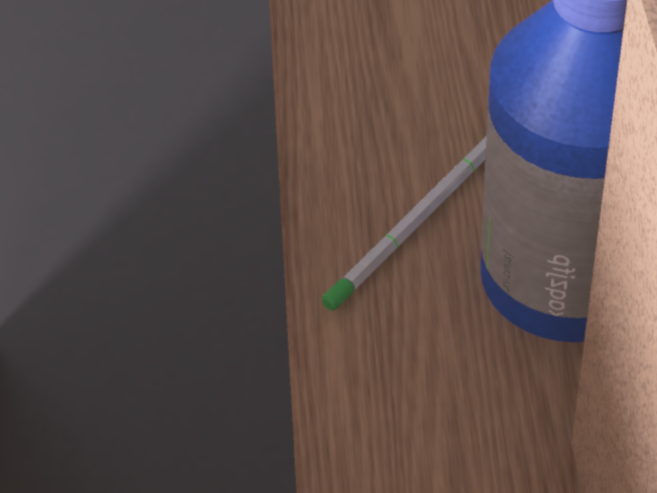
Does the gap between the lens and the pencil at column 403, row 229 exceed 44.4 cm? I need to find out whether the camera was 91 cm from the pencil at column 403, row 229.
yes
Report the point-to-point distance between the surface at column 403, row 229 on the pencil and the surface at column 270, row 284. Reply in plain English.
Estimated: 103.2 cm.
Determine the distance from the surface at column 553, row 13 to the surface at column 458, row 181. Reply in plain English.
Just about 13.7 cm.
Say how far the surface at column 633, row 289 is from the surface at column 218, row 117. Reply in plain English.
I get 138.8 cm.
